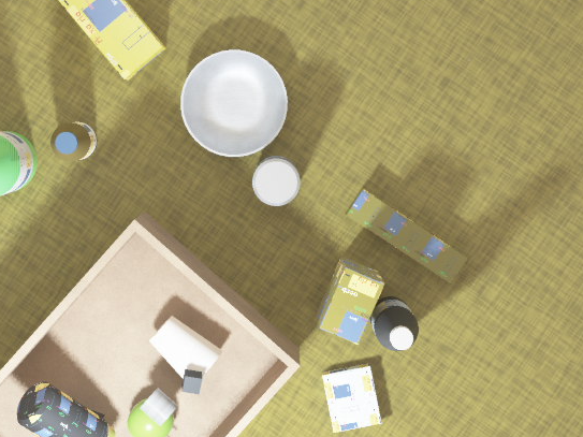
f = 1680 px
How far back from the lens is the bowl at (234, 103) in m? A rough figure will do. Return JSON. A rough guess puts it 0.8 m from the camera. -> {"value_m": 2.4}
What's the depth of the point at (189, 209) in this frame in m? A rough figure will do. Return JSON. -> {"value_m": 2.4}
